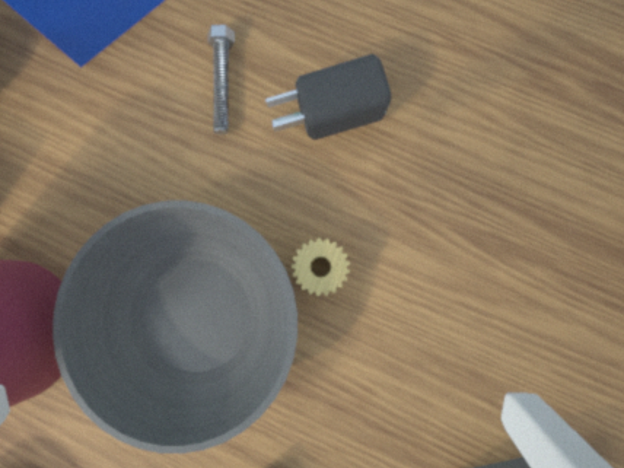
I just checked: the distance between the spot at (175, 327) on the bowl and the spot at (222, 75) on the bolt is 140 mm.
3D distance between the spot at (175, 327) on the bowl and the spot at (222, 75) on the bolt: 140 mm
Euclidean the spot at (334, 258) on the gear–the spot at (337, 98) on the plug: 78 mm
